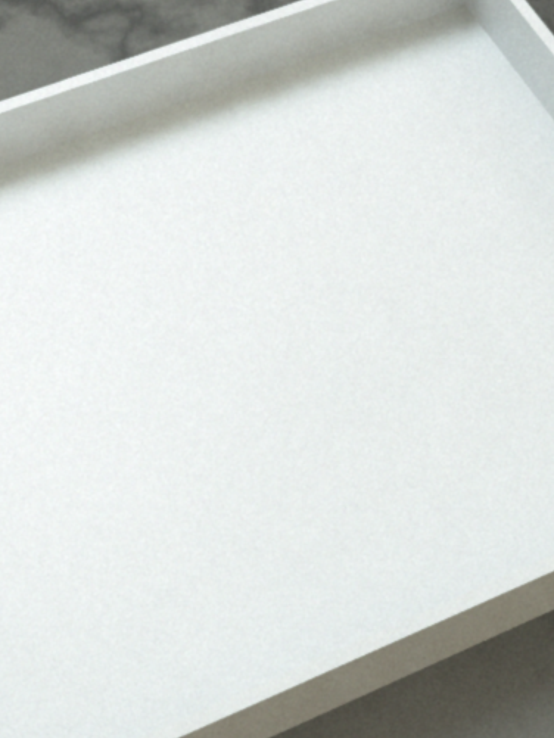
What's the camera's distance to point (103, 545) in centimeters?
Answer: roughly 40.1 cm
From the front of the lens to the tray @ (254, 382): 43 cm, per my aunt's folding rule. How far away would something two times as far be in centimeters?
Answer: 86 cm
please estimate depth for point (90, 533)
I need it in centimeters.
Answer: roughly 40.5 cm
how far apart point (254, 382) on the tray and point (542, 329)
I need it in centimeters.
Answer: roughly 7.6 cm
